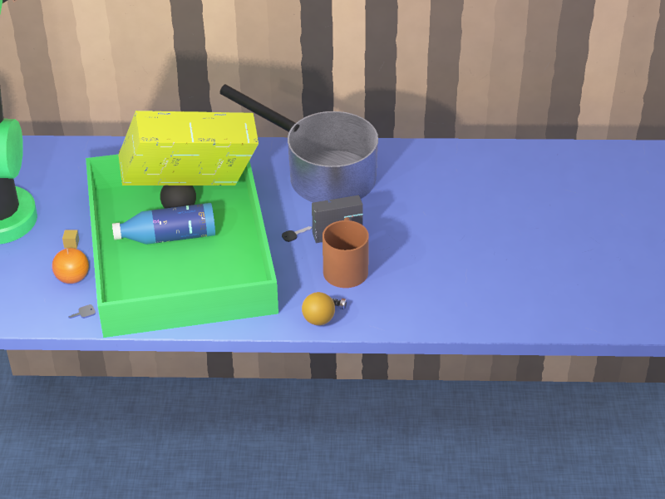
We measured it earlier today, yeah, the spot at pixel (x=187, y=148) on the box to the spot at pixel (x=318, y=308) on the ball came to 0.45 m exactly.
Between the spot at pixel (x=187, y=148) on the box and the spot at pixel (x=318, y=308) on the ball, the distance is 0.45 m.
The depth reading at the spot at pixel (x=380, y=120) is 3.56 m.
